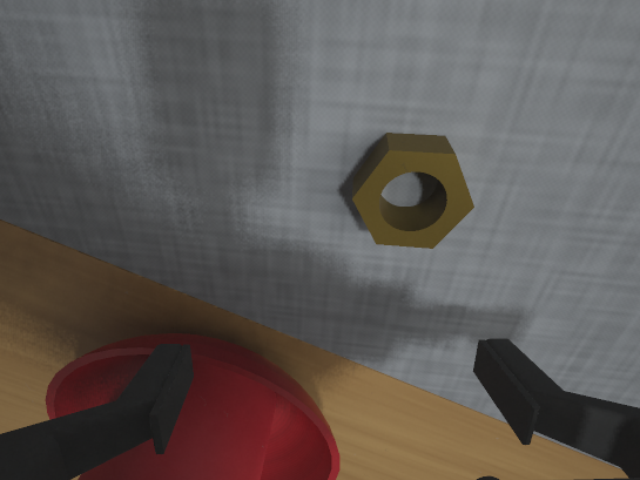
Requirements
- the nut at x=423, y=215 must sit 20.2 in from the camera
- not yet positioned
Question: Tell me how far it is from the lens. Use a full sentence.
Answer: The distance between the lens and the nut at x=423, y=215 is 4.1 in.

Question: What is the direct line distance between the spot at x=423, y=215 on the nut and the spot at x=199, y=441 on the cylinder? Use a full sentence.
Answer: Measured point to point, the spot at x=423, y=215 on the nut and the spot at x=199, y=441 on the cylinder are 3.7 in apart.

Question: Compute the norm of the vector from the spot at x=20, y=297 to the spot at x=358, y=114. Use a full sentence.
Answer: The straight-line distance between the spot at x=20, y=297 and the spot at x=358, y=114 is 5.7 in.

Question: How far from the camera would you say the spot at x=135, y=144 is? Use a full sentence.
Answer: The distance between the lens and the spot at x=135, y=144 is 4.2 in.

